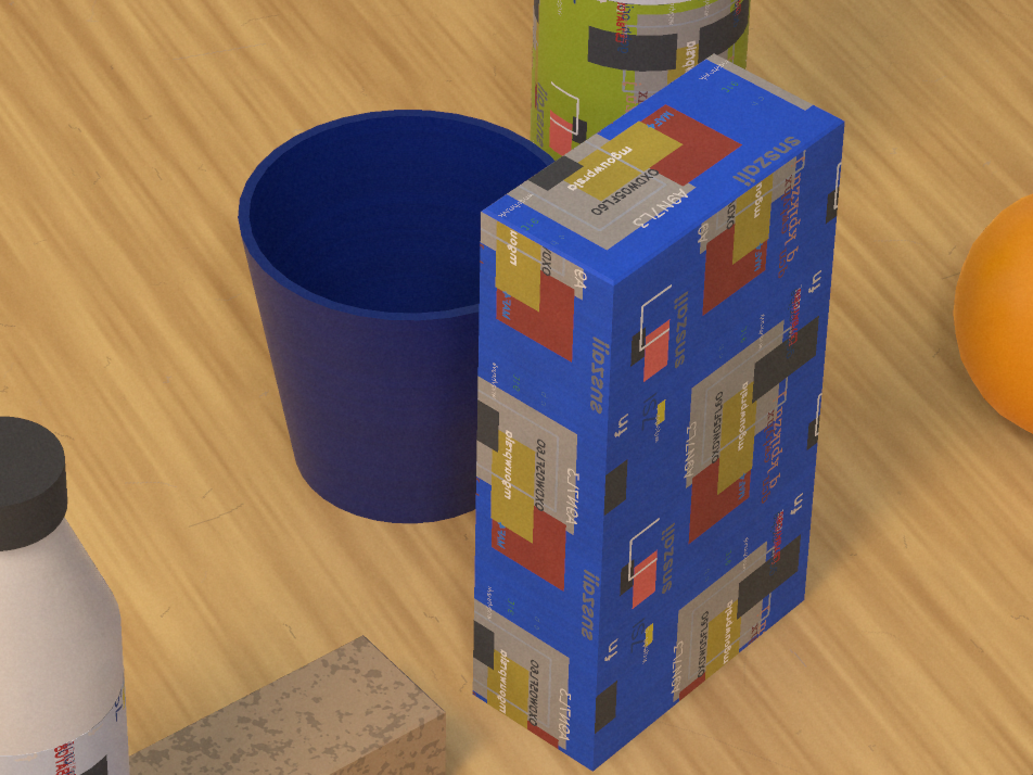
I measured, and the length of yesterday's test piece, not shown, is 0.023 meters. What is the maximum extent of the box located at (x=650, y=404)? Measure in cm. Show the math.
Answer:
Distance from the camera ≈ 105.3 cm
Edge pixels: (613, 753), (670, 83)
Size in pixels = sqrt((670 - 613)^2 + (753 - 83)^2) = 672 px
Focal length ≈ 4220 px
Physical size = distance from the camera * size in pixels / focal length = 105.3 * 672 / 4220 = 16.8 cm
